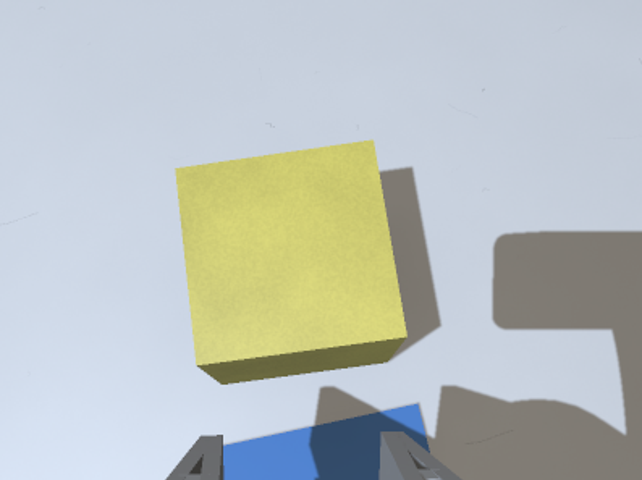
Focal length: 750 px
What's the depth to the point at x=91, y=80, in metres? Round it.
0.25
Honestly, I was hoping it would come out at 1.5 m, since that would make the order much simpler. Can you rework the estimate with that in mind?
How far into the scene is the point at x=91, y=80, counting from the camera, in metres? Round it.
0.25
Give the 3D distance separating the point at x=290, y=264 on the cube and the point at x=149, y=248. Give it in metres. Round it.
0.07
